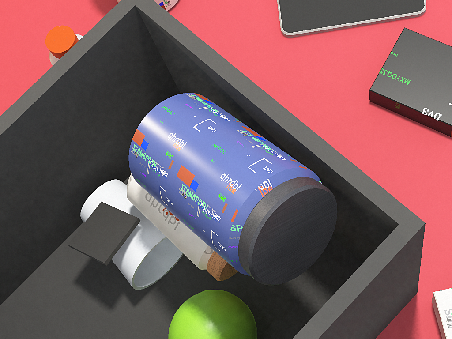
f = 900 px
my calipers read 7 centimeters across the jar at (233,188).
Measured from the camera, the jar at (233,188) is 50 centimeters away.
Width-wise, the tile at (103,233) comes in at 4 centimeters.
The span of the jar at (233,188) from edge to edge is 7 centimeters.
